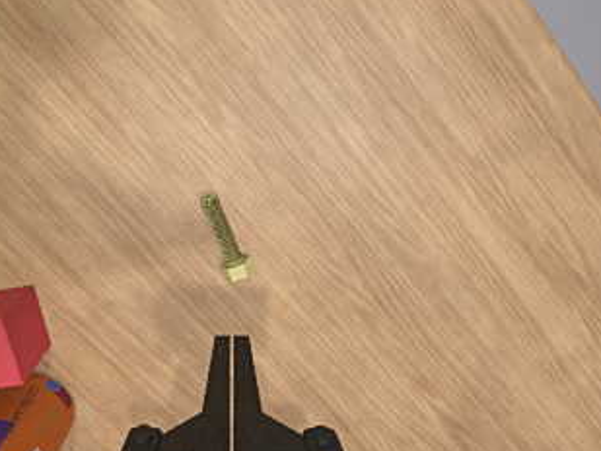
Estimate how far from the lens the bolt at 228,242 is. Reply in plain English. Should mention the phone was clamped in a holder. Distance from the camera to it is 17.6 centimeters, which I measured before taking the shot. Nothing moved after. The camera is 17.6 centimeters from the bolt at 228,242.
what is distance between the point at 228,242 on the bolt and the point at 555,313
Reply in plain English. 14.5 centimeters
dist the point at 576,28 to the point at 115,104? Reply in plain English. Straight line: 68 centimeters.
